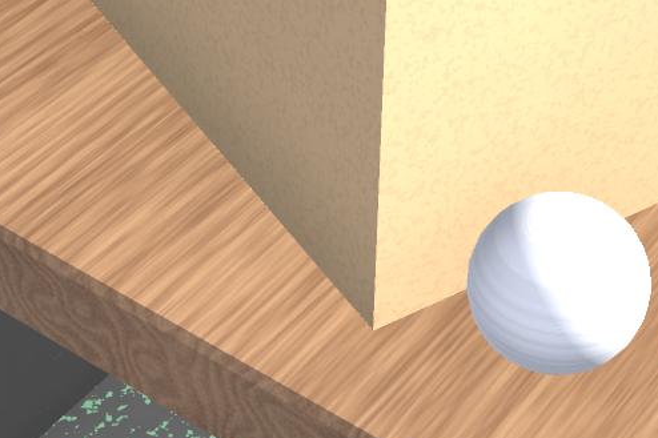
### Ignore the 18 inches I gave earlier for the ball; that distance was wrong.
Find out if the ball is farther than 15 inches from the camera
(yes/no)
no

